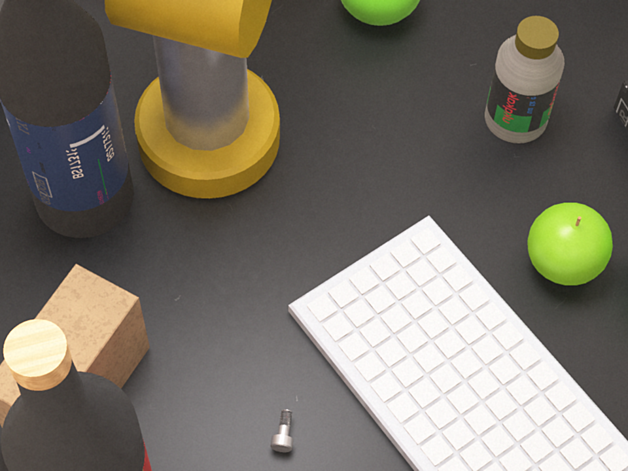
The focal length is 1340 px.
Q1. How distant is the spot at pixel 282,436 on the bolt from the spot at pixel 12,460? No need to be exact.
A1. approximately 25 centimetres

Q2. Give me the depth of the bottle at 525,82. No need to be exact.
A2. approximately 99 centimetres

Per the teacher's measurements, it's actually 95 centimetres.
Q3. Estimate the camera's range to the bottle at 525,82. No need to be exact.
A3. 95 centimetres

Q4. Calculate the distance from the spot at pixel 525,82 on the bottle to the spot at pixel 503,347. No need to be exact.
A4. approximately 19 centimetres

